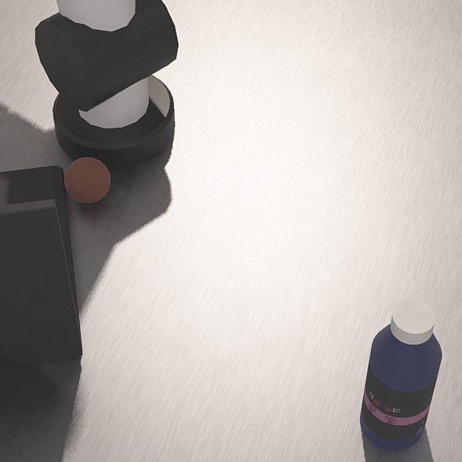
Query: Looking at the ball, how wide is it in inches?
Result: 1.6 in
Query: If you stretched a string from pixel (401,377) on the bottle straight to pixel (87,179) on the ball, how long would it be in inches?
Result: 14.3 in
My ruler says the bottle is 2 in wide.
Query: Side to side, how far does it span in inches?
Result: 2 in
